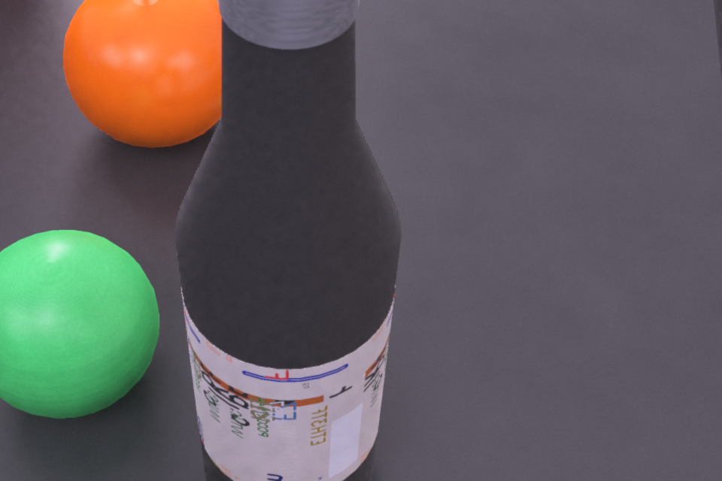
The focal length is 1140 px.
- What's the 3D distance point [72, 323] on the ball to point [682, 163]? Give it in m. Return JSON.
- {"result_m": 0.285}
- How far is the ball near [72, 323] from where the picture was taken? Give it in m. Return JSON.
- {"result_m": 0.373}
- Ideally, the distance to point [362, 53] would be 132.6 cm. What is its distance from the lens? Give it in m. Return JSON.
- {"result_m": 0.55}
